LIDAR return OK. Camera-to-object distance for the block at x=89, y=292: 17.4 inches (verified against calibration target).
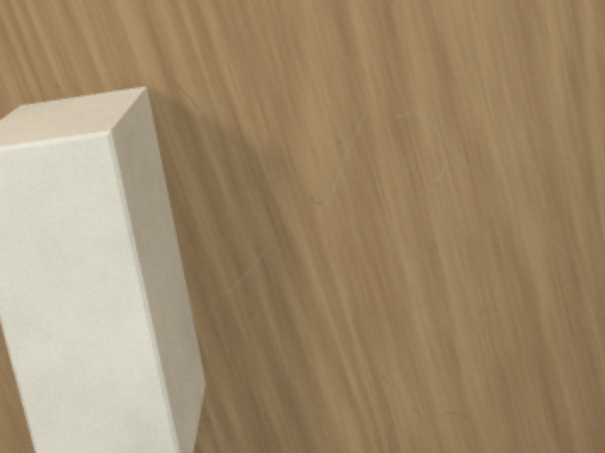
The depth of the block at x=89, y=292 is 17.4 inches.
